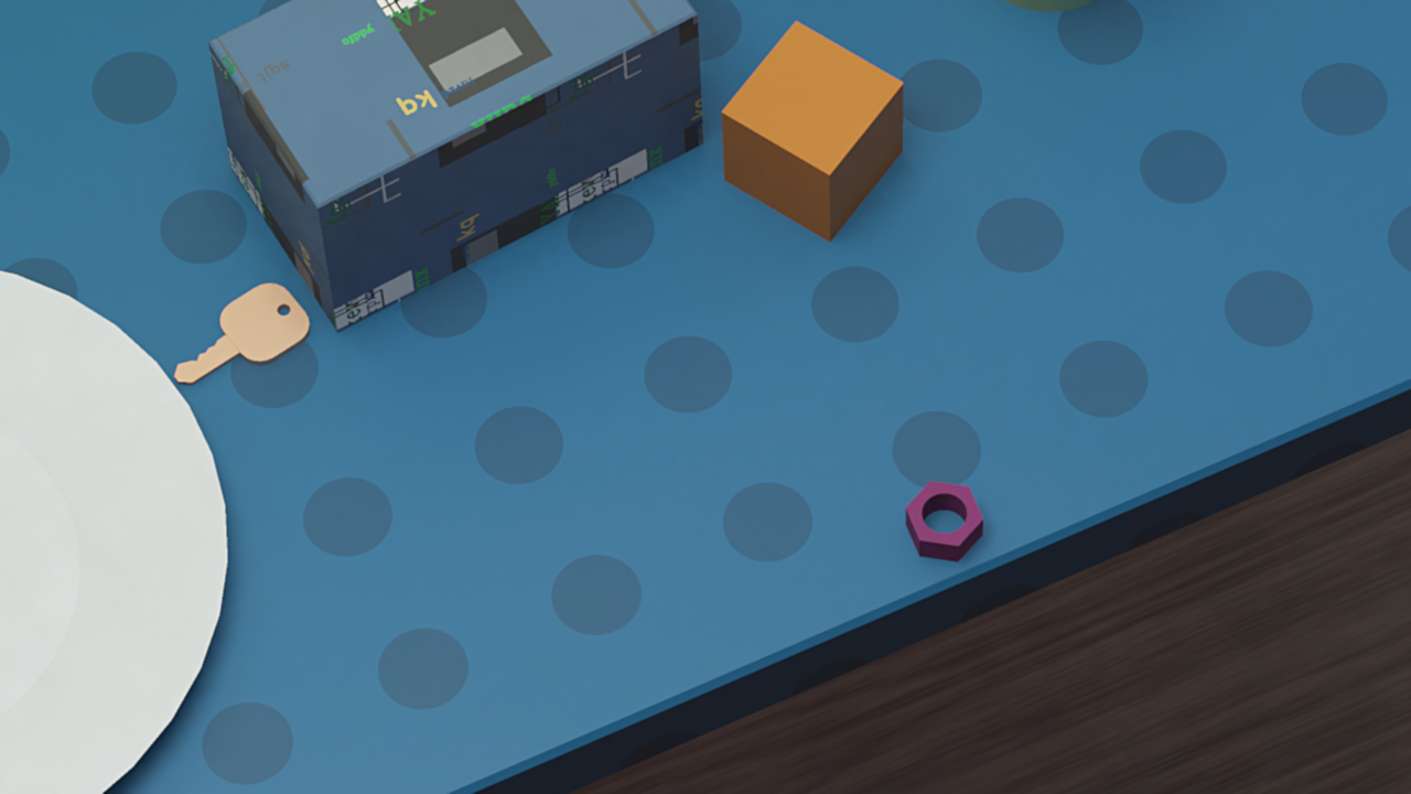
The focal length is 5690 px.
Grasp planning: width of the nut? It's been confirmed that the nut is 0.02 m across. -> 0.02 m
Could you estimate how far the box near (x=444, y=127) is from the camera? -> 1.45 m
